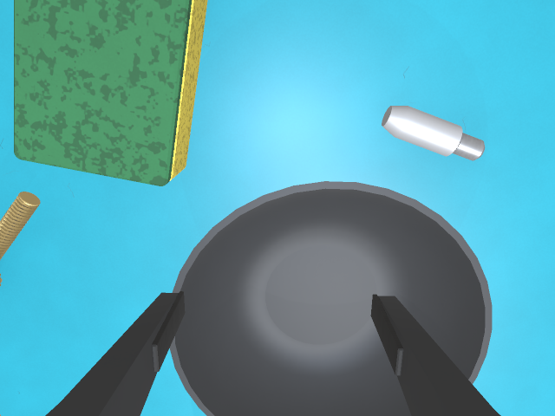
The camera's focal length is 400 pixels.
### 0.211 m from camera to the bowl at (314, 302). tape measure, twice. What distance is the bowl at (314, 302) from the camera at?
0.211 m

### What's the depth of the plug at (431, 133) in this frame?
~0.174 m

